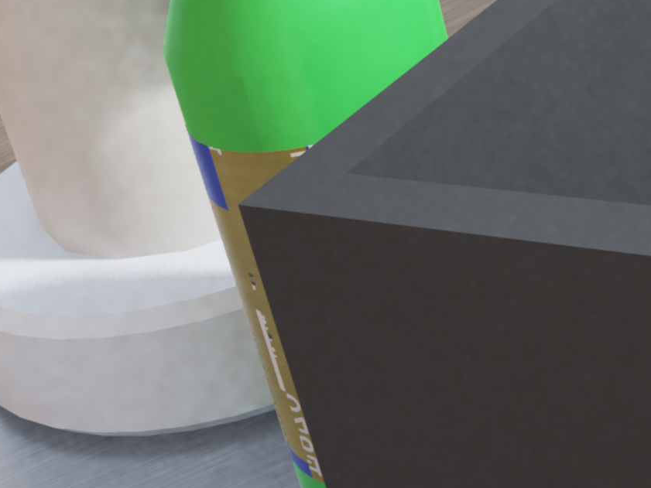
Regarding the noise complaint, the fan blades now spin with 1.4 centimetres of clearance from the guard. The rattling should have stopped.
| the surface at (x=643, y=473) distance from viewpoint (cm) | 25.5 |
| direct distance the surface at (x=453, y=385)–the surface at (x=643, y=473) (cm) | 3 |
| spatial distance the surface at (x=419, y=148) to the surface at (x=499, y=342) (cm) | 4.4 |
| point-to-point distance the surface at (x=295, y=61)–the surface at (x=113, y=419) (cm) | 14.2 |
